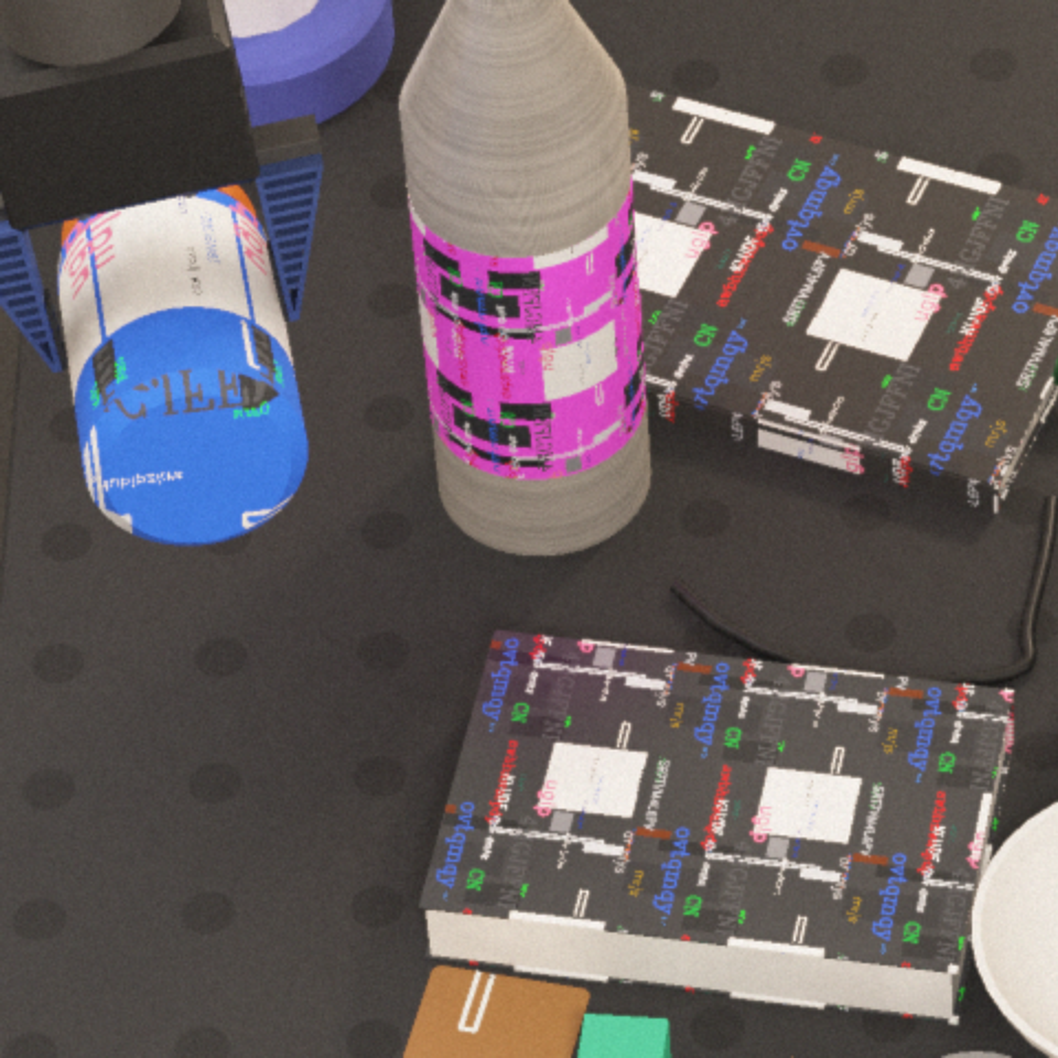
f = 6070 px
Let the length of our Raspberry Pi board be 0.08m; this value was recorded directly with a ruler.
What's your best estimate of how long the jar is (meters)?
0.12m
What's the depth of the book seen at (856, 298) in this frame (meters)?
2.21m
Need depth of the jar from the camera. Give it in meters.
1.91m
